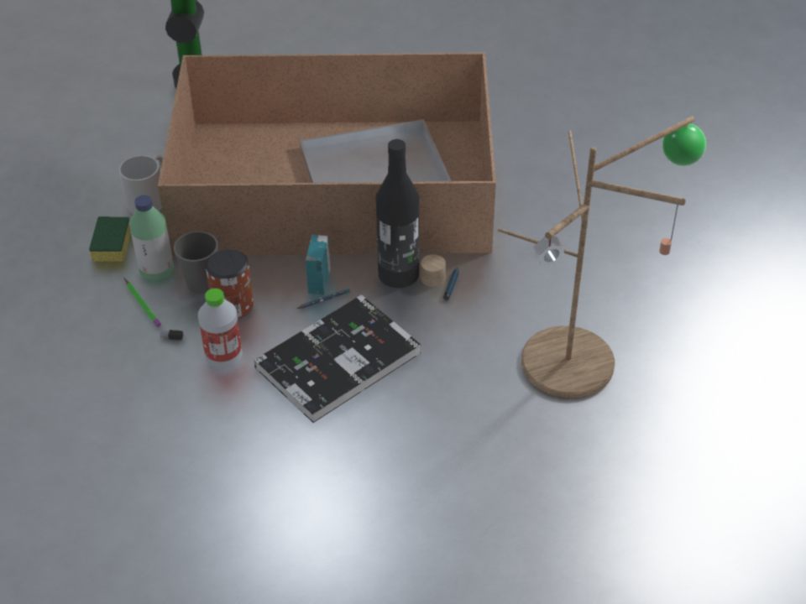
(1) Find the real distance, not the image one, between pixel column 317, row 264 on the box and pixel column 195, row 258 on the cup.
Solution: 0.8 feet.
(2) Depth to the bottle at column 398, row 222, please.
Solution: 7.5 feet.
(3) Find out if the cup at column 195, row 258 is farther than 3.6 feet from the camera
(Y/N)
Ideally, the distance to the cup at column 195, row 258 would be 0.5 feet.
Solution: Y.
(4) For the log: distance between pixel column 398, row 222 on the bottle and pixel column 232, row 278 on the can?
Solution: 1 foot.
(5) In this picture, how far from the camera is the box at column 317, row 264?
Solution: 7.6 feet.
